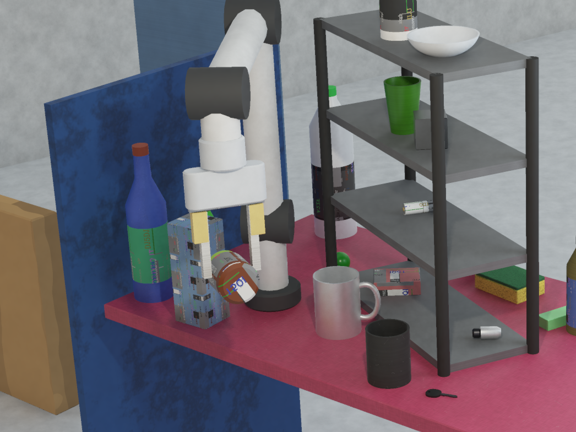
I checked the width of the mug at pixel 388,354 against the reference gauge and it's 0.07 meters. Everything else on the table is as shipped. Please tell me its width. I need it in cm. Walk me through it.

Real size ≈ 7.0 cm (given)
So the width is 7.0 cm.
